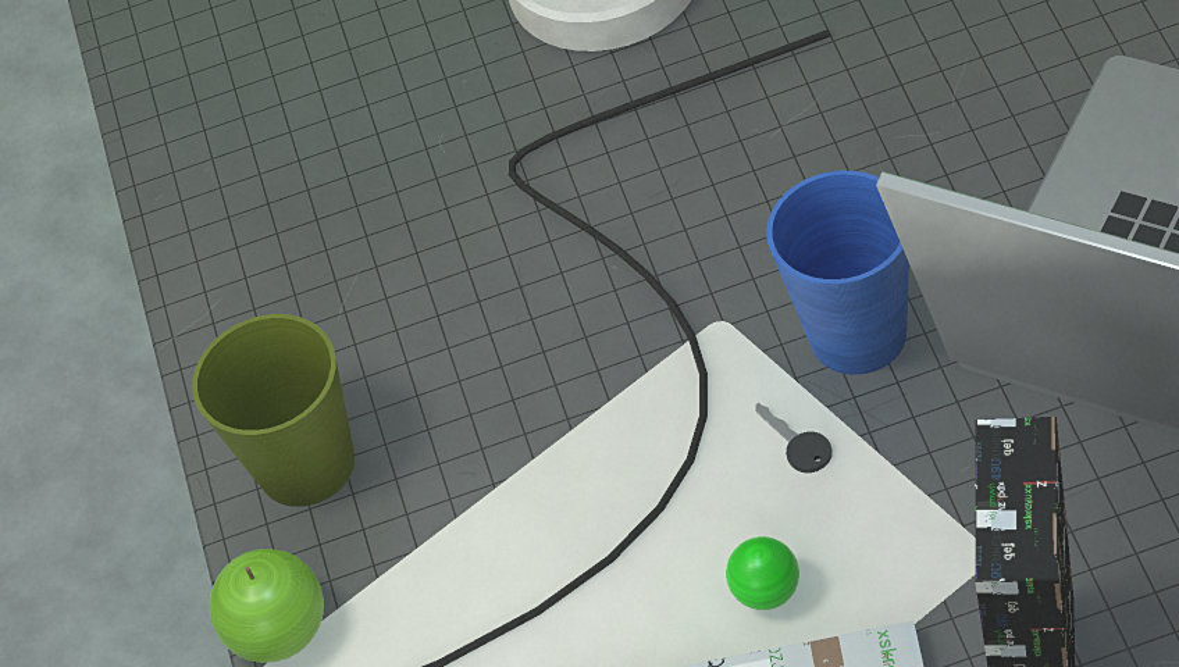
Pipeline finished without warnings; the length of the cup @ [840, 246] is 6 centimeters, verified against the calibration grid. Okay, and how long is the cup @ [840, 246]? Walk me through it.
True size: about 6.0 cm, as given
So the length is 6.0 cm.
